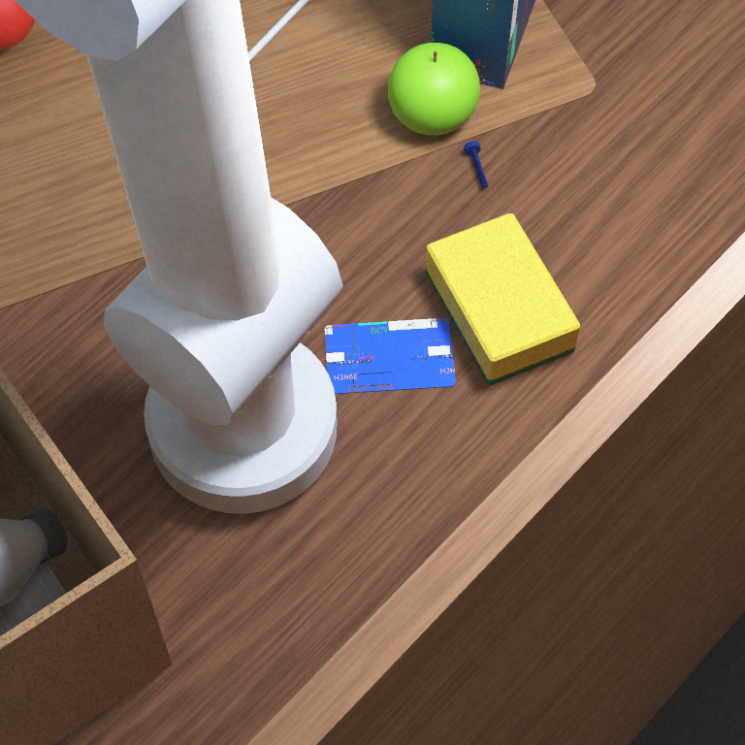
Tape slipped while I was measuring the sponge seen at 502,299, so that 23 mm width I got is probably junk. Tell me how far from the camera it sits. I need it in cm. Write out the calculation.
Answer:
Real size ≈ 7.2 cm
Edge pixels: (454, 324), (548, 271)
Apparent size = √((548 − 454)² + (324 − 271)²) = 108 px
Focal length ≈ 1590 px
Depth = focal length × real size / apparent size = 1590 × 7.2 / 108 = 106.0 cm
